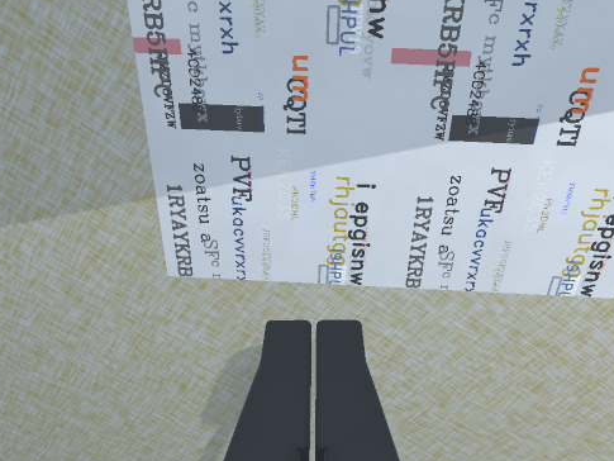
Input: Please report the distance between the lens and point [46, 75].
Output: That's 0.276 meters.
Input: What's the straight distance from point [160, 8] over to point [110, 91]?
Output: My estimate is 0.054 meters.
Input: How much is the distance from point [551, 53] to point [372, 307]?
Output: 0.183 meters or so.
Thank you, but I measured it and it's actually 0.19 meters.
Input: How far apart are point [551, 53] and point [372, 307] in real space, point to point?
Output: It comes to 0.19 meters.
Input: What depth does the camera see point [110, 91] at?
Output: That's 0.288 meters.
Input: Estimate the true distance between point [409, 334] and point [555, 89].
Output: It comes to 0.187 meters.
